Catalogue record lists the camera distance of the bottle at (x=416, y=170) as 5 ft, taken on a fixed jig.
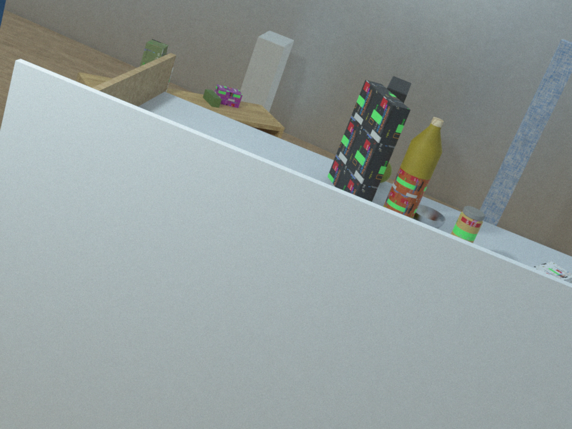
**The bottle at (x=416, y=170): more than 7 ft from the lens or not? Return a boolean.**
False

